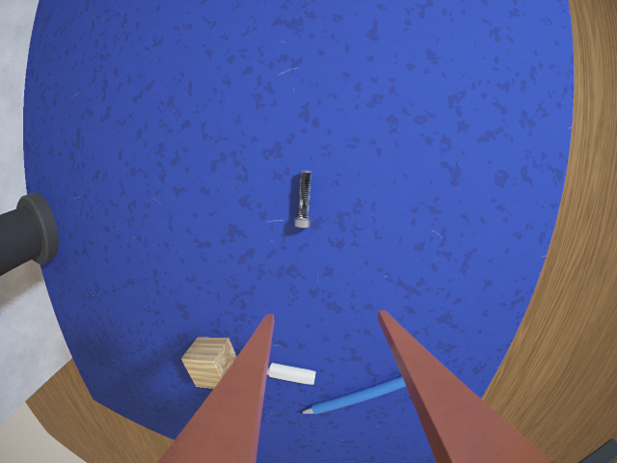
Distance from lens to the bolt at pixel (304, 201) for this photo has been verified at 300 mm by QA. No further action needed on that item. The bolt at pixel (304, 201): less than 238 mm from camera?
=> no
